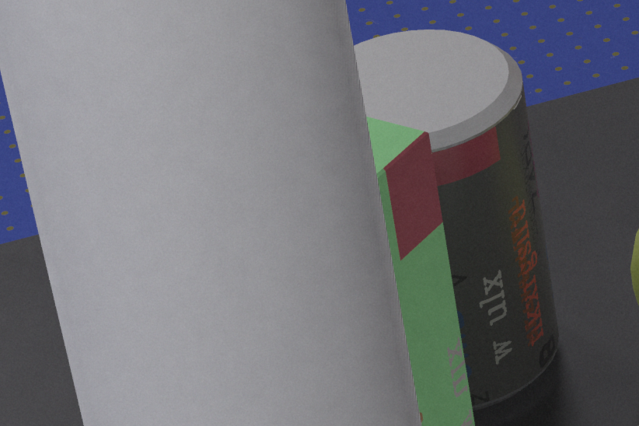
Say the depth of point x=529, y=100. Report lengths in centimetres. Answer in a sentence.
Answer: Its depth is about 327 centimeters.
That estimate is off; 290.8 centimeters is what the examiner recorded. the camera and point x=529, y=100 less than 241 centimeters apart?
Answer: No.
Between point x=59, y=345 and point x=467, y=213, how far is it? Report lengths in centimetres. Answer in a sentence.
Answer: It comes to 16.4 centimeters.
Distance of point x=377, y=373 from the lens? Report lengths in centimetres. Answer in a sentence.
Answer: The depth is 81 centimeters.
